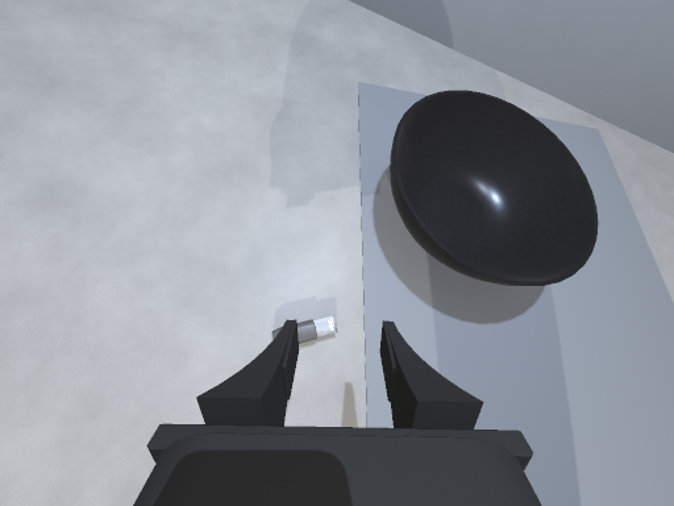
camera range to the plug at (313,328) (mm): 180
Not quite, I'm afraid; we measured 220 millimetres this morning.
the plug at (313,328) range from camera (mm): 220
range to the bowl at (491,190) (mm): 318
